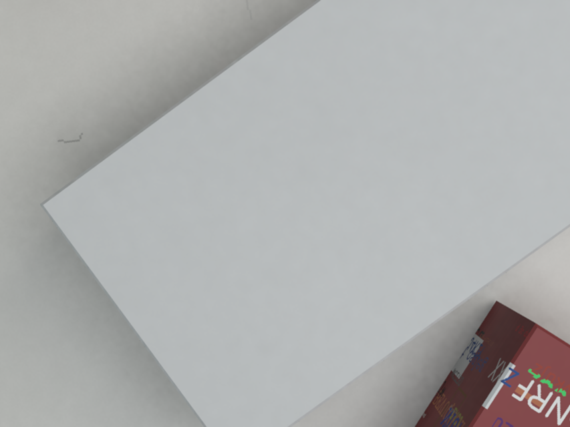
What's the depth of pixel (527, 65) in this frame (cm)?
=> 24.2 cm
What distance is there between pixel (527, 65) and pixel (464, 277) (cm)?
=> 5.9 cm
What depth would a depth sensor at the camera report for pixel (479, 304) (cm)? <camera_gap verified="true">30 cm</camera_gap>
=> 30 cm
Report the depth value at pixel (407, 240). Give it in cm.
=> 24.3 cm
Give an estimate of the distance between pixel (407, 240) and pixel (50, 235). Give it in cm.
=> 12.4 cm
